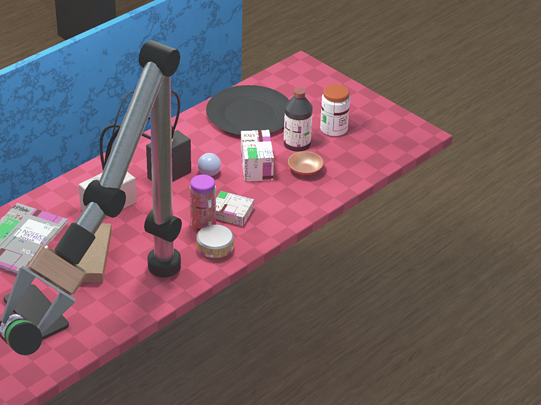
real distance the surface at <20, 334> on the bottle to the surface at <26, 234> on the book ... 2 feet
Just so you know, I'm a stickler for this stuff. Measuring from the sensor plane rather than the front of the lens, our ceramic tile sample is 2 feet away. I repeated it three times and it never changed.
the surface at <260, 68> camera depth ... 17 feet
